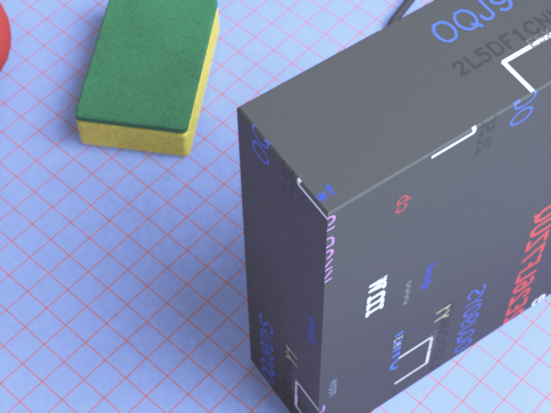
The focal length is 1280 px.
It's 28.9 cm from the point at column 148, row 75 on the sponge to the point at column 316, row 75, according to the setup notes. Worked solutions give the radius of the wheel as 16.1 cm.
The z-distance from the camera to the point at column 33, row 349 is 75.4 cm.
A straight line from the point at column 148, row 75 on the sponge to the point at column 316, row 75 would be 28.9 cm long.
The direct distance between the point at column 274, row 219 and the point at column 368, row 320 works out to 8.3 cm.
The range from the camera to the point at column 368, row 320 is 62.4 cm.
